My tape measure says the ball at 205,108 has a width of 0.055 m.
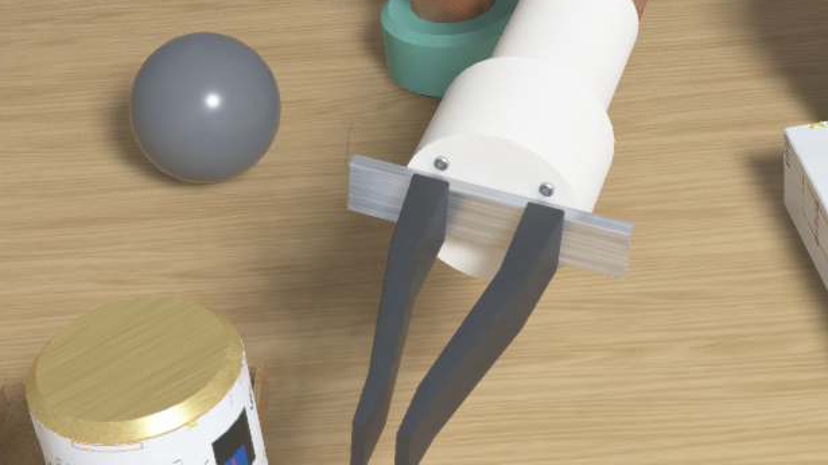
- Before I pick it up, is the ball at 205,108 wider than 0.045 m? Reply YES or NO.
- YES
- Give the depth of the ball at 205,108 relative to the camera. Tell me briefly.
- The distance from the camera to the ball at 205,108 is 0.718 m.
